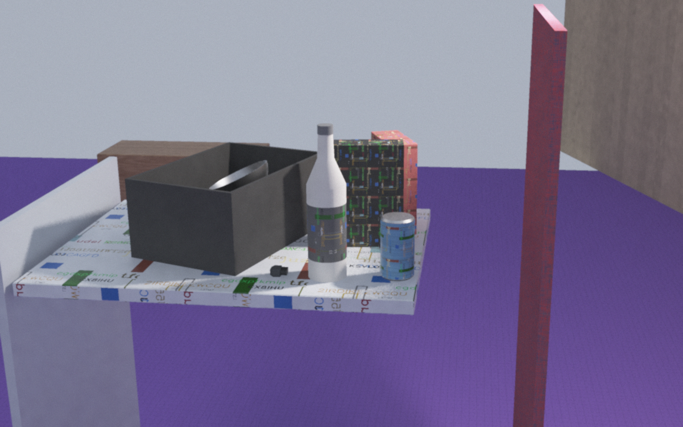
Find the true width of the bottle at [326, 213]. 0.07 metres
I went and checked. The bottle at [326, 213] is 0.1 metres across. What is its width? 0.1 metres
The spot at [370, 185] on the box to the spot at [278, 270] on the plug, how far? 0.38 metres
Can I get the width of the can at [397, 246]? 0.09 metres
